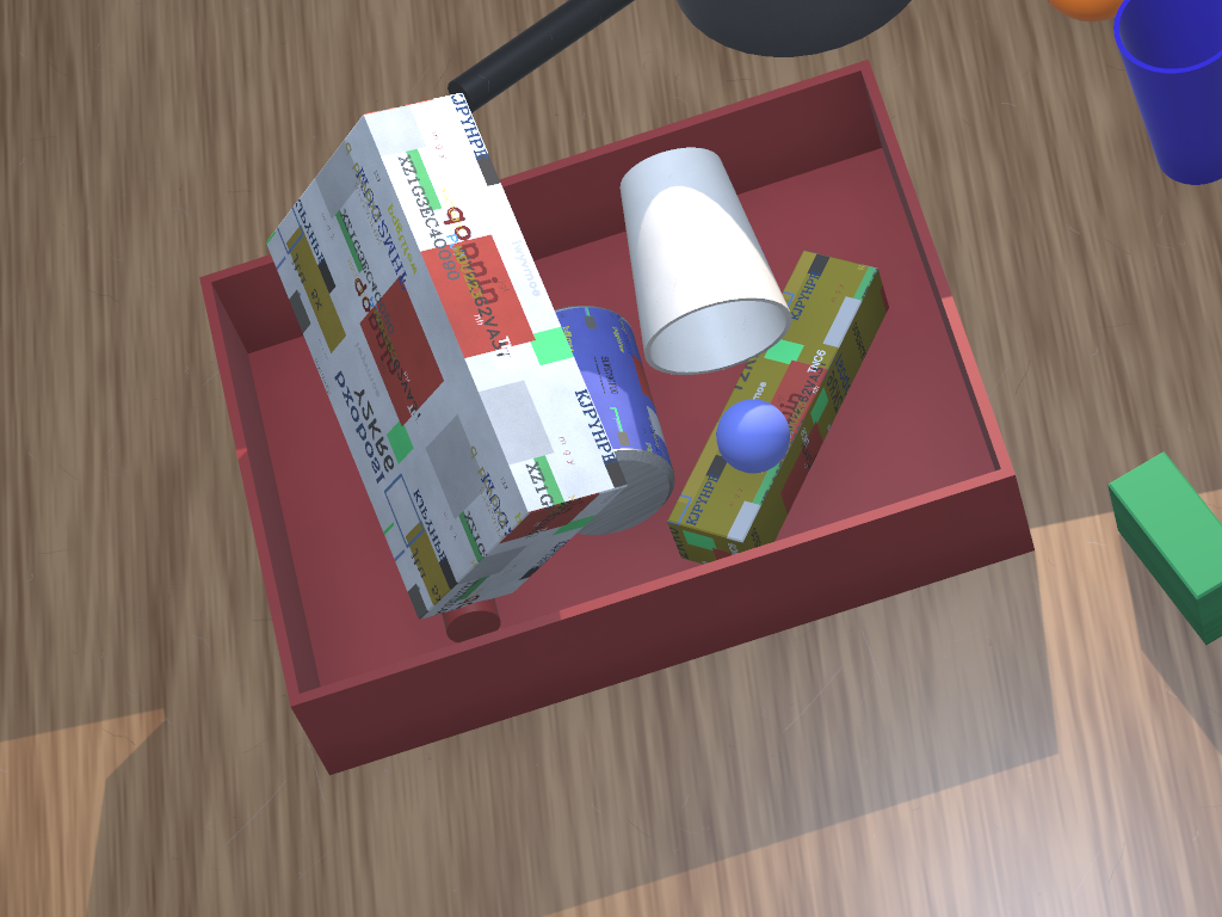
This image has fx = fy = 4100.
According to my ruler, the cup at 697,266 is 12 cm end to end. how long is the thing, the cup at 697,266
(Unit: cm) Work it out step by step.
Physical span = 12.0 cm (your figure)
Answer: 12.0 cm
